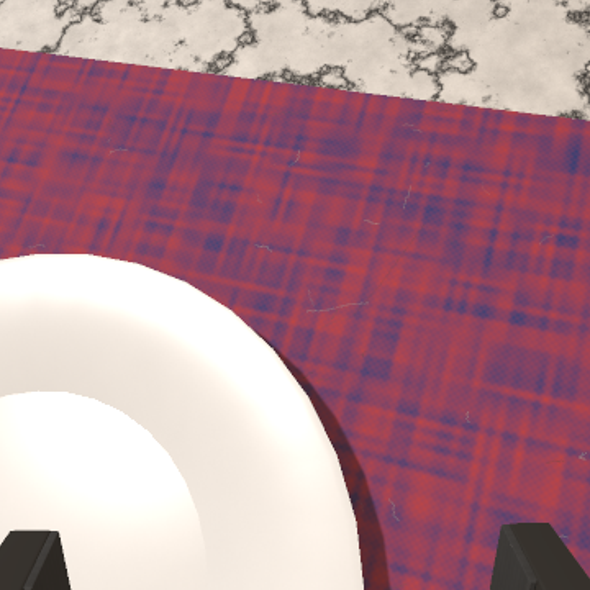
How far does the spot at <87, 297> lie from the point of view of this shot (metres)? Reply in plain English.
0.22 meters or so.
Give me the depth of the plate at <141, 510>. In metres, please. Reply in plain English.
Looks like 0.196 meters.
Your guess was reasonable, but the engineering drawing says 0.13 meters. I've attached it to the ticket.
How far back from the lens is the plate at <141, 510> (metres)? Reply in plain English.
That's given as 0.13 meters.
